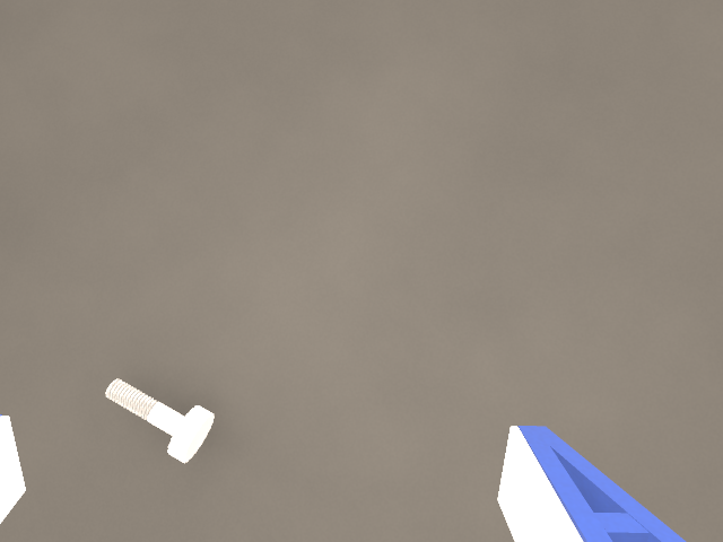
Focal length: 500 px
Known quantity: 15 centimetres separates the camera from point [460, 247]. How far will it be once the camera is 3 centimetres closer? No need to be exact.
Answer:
That comes to 12 centimetres.
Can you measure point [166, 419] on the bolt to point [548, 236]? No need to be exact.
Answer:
12 centimetres
